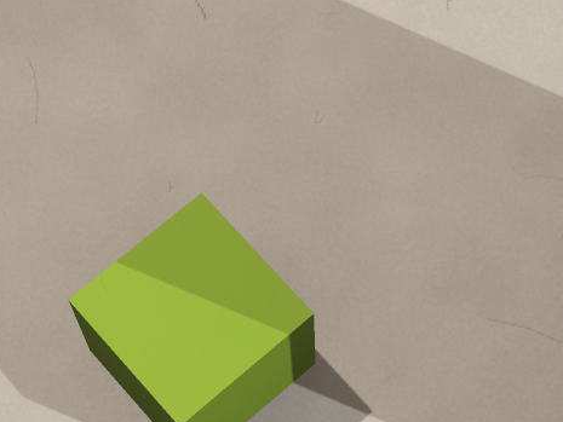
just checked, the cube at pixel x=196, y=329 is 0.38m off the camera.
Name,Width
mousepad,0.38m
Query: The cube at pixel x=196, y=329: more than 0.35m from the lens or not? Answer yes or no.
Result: Yes
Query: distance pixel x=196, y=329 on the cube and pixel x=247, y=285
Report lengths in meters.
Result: 0.014
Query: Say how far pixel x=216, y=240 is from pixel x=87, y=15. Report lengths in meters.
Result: 0.09
